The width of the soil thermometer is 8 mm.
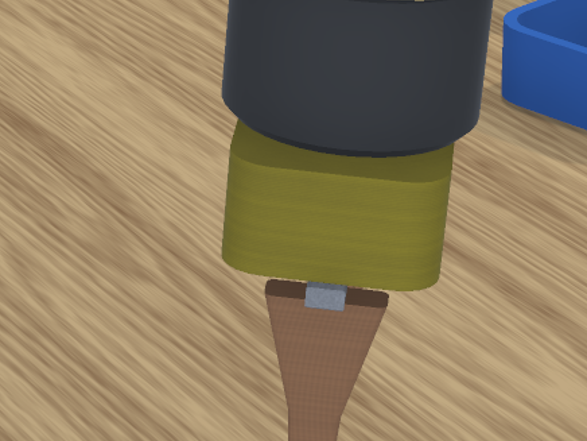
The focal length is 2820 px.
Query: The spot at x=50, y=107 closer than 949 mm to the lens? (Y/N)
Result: N.
